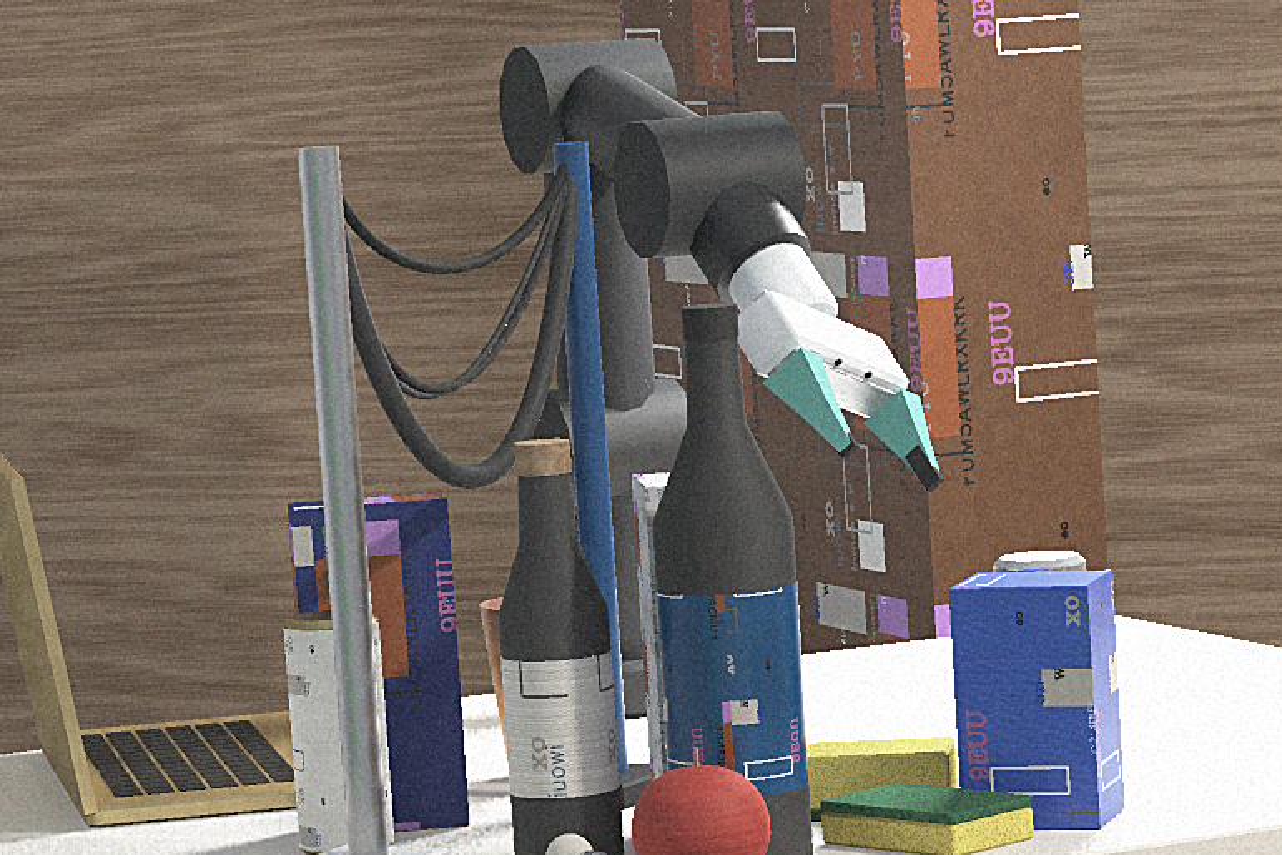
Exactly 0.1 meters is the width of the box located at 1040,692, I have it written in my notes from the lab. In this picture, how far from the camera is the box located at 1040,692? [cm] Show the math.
Real span: about 10.0 cm, as given
Edge pixels: (954, 705), (1117, 697)
Span in pixels = sqrt((1117 - 954)^2 + (705 - 697)^2) = 163 px
Focal length: about 5350 px
Distance = focal length * real span / span in pixels = 5350 * 10.0 / 163 = 328.2 cm
